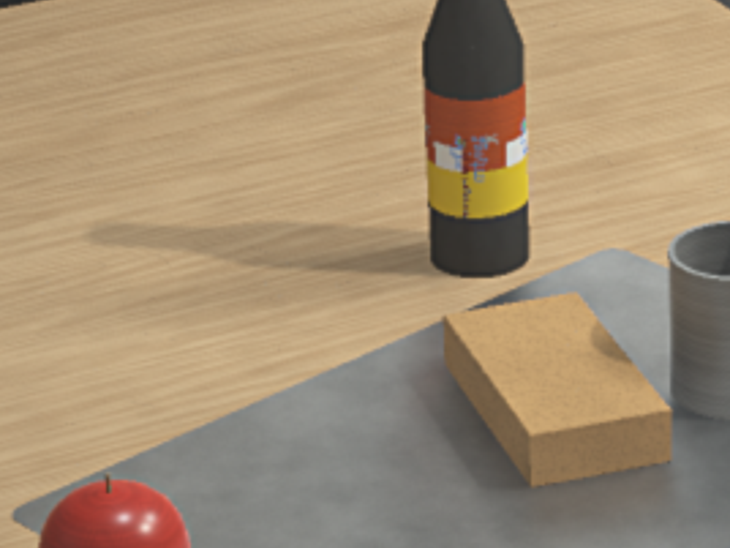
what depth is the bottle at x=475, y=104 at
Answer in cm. 220cm
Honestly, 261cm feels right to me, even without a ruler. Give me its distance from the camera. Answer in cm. 220cm
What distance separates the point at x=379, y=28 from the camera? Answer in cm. 261cm
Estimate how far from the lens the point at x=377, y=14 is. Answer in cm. 263cm
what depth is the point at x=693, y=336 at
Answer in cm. 206cm
